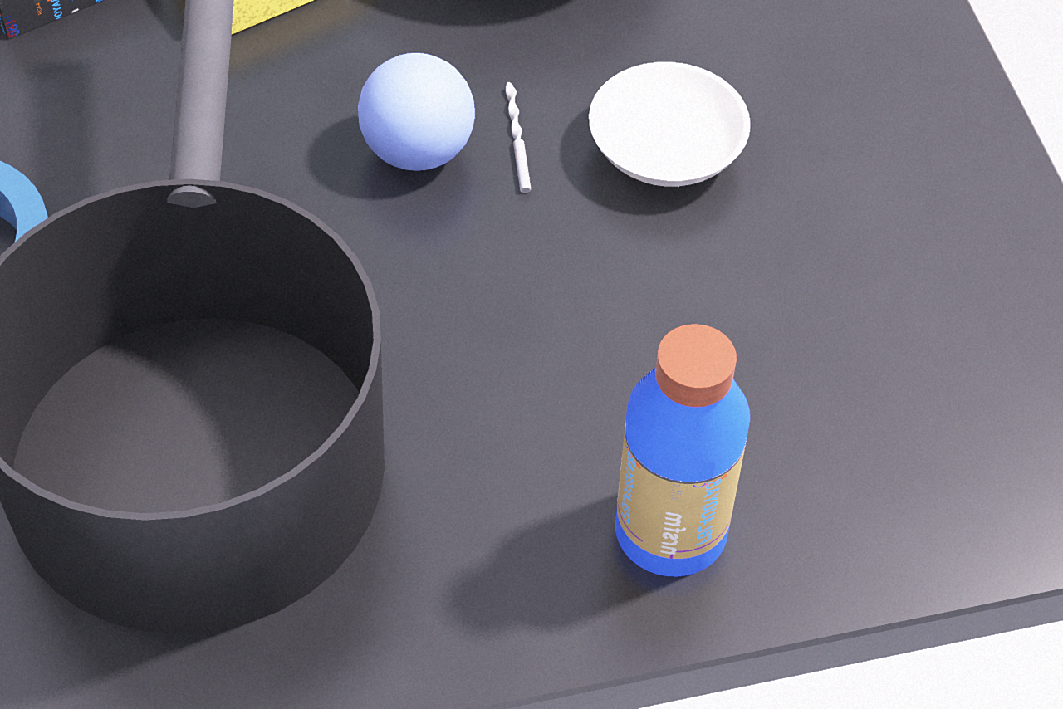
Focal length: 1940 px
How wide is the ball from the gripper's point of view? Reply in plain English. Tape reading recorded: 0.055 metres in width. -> 0.055 metres, as you mentioned.
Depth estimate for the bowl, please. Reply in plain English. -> 0.973 metres.
